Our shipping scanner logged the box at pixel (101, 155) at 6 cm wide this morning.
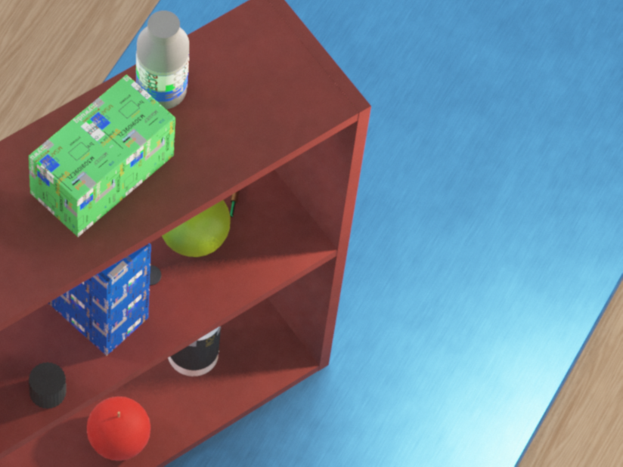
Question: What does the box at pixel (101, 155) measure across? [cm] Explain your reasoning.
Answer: Physical size = 6.0 cm (given)
There's nothing to calculate: the width is 6.0 cm.
